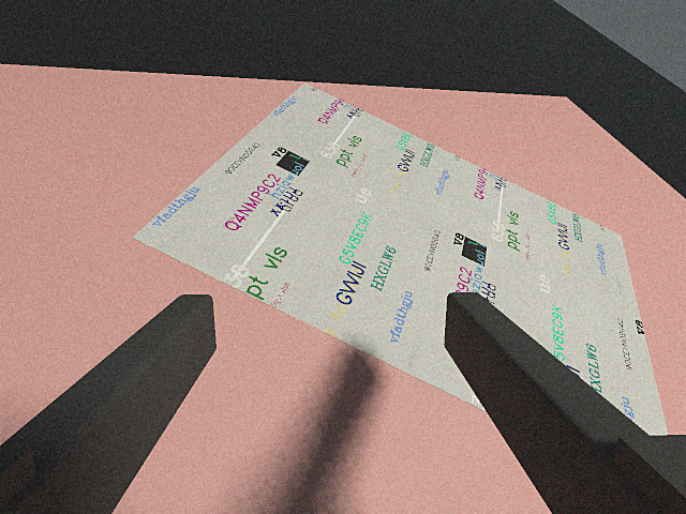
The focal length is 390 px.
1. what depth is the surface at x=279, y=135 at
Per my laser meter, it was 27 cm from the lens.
27 cm.
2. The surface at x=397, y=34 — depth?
About 230.8 cm.
